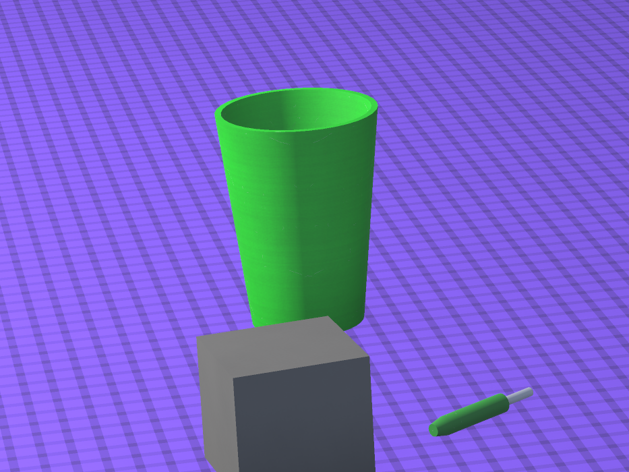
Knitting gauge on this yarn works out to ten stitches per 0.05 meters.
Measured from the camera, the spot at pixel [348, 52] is 1.95 meters away.
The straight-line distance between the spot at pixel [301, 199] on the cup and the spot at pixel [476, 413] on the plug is 0.15 meters.
